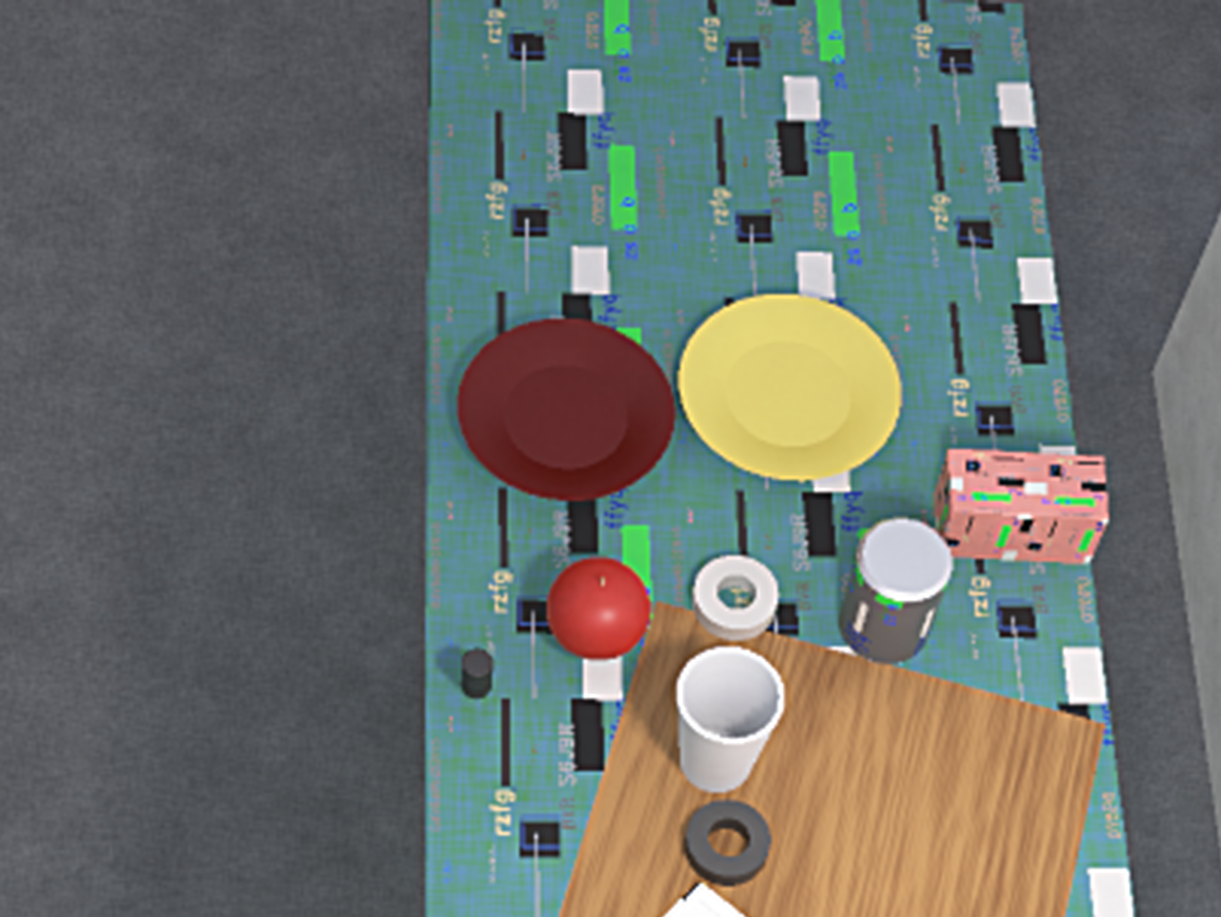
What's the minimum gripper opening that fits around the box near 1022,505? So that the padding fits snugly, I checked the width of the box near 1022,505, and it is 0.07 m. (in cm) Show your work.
Actual size = 7.0 cm, as given
Answer: 7.0 cm
